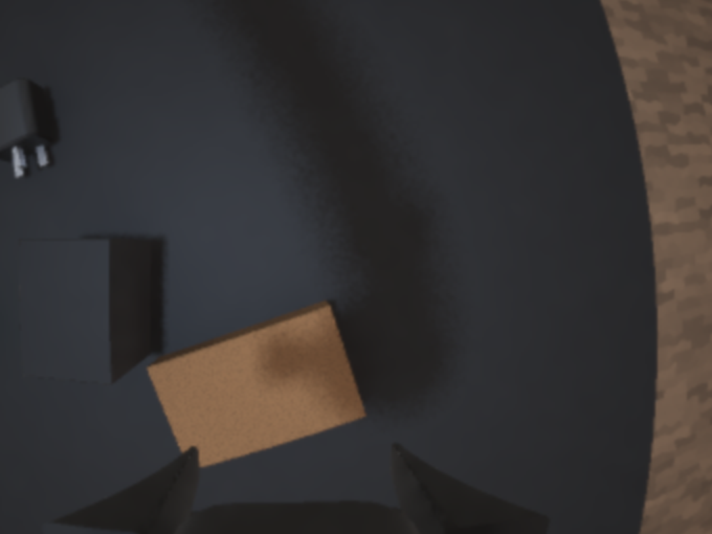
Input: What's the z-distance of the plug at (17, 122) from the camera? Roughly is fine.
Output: Approx. 26 cm
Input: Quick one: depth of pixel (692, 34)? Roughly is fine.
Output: Approx. 124 cm
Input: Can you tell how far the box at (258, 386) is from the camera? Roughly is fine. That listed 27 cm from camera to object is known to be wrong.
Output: Approx. 30 cm
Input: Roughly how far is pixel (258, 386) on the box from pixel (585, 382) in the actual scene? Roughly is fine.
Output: Approx. 26 cm
